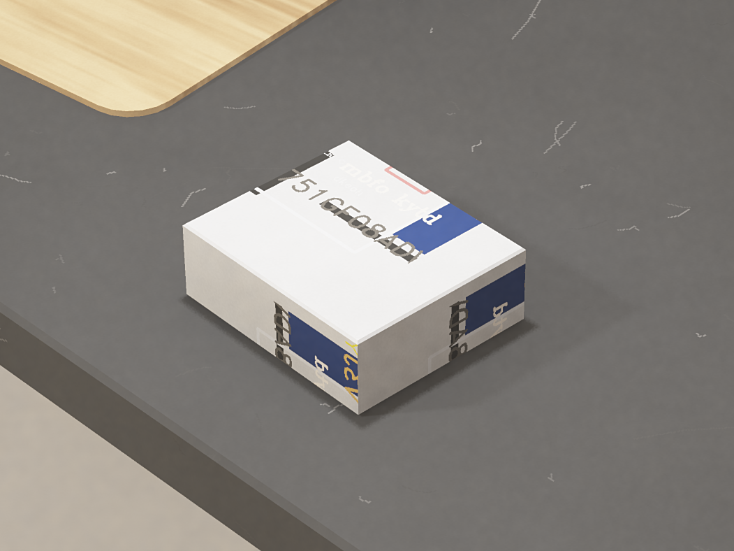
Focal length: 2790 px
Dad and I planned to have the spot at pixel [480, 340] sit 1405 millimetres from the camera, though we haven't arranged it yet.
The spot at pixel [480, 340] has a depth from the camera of 871 millimetres.
